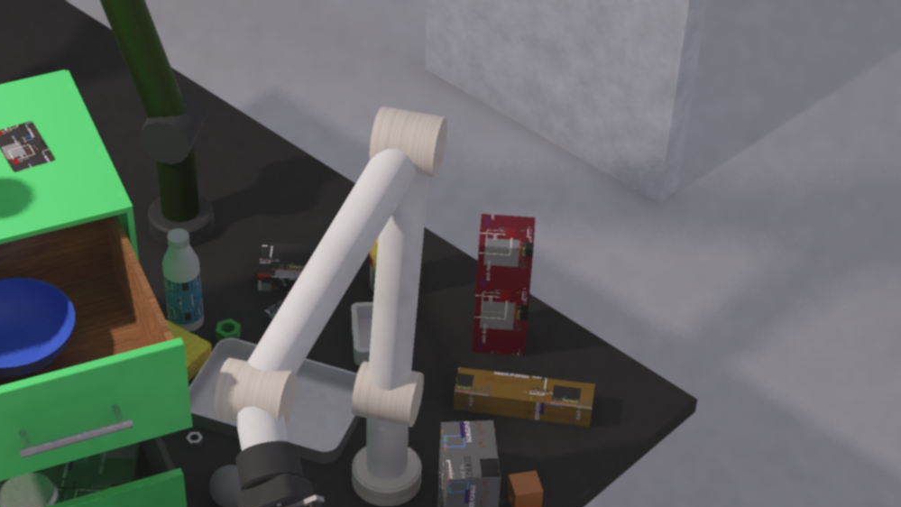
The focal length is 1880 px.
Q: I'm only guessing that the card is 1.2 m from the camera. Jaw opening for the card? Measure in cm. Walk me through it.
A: Depth ≈ 228.9 cm
Edges: (4, 157), (41, 135)
Apparent size = √((41 − 4)² + (157 − 135)²) = 43 px
Real size = depth × apparent size / focal length = 228.9 × 43 / 1880 = 5.2 cm
